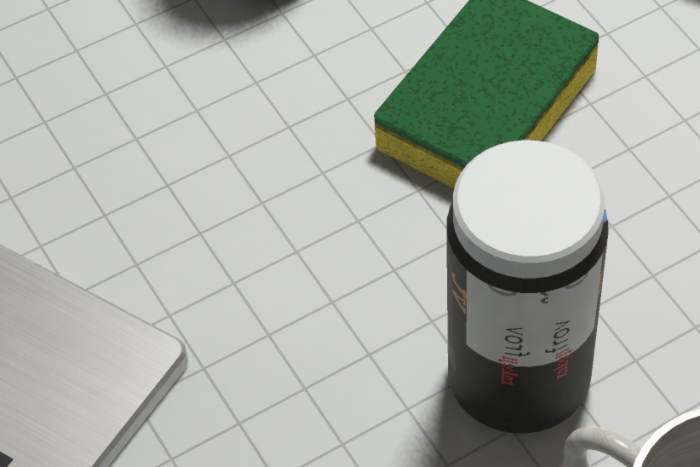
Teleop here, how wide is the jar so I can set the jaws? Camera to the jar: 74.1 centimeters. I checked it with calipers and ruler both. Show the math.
Distance from the camera = 74.1 cm (as stated)
Edge pixels: (447, 287), (601, 287)
Apparent size = 601 - 447 = 154 px
Focal length ~ 1830 px
Physical size = distance from the camera * apparent size / focal length = 74.1 * 154 / 1830 = 6.2 cm
